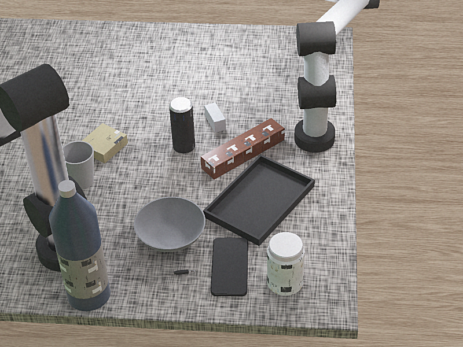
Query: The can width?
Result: ~0.05 meters
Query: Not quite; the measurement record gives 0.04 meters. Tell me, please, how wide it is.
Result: 0.04 meters
